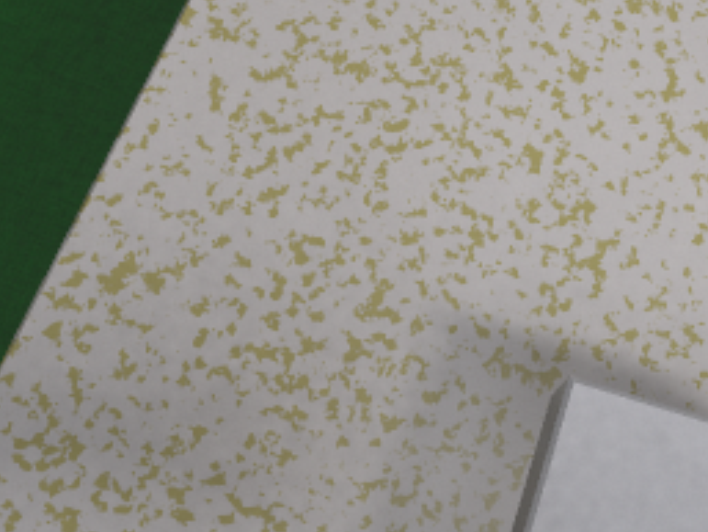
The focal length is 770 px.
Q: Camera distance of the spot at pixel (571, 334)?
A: Around 20 cm
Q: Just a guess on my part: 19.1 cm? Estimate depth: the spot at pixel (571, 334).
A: Around 20 cm
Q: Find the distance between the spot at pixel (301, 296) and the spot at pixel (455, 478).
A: Around 6.3 cm
